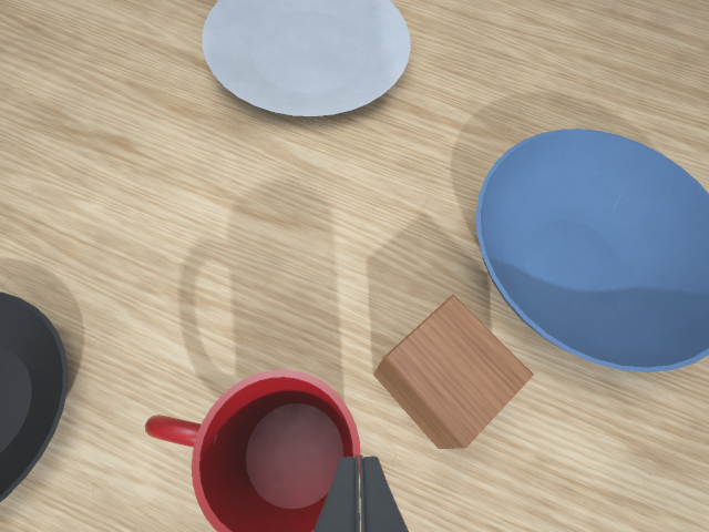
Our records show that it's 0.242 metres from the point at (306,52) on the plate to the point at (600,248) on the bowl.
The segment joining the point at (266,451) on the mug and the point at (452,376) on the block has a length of 0.098 metres.
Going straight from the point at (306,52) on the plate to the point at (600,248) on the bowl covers 0.242 metres.
